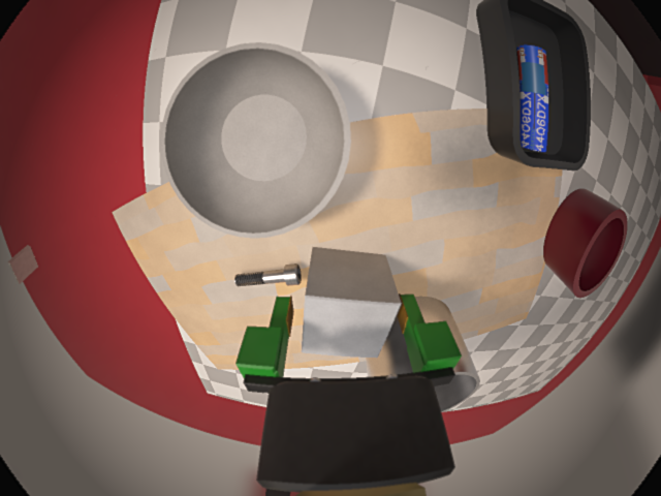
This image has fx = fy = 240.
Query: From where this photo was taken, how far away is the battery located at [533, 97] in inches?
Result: 3.5 in
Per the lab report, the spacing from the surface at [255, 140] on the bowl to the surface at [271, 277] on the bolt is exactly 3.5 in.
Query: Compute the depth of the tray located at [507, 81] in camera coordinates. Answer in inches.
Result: 3.2 in
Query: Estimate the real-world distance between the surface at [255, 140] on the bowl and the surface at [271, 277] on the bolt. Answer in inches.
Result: 3.5 in
